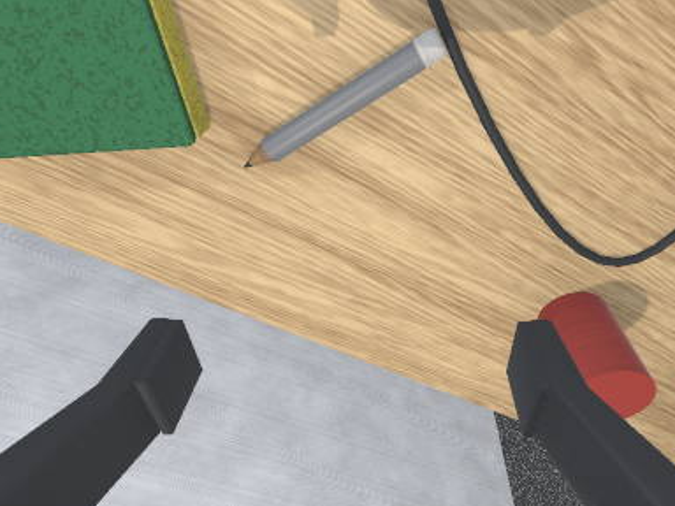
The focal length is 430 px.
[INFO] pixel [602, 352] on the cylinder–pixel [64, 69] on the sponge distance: 29.9 centimetres.
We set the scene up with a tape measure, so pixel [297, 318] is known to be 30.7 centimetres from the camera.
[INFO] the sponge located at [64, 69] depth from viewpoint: 19.9 centimetres.
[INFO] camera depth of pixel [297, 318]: 30.7 centimetres.
